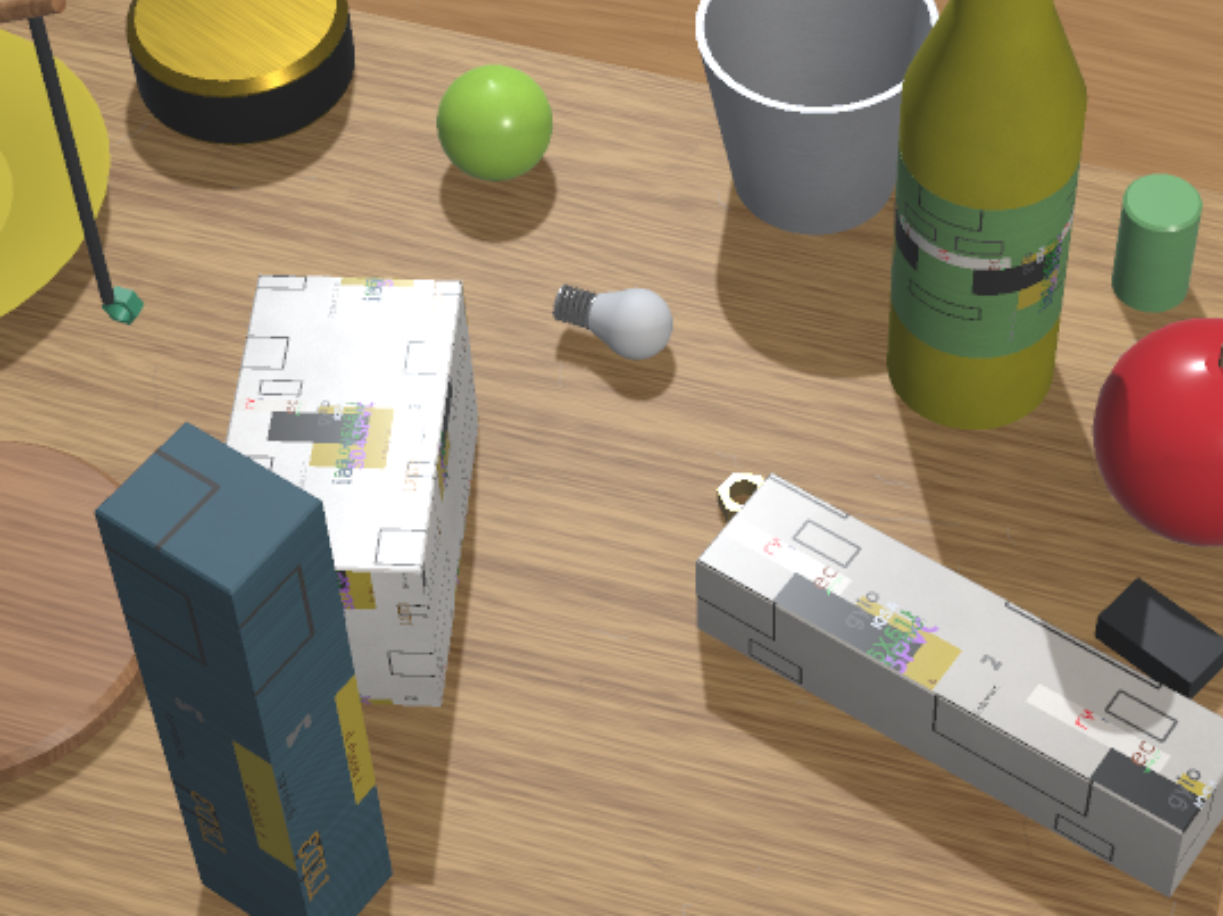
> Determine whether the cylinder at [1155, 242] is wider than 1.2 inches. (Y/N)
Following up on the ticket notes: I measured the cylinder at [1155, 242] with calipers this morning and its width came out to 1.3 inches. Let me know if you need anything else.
Y
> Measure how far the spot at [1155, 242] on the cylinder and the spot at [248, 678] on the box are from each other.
18.9 inches
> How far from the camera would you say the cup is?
53 inches
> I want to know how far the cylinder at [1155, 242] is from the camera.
49.6 inches
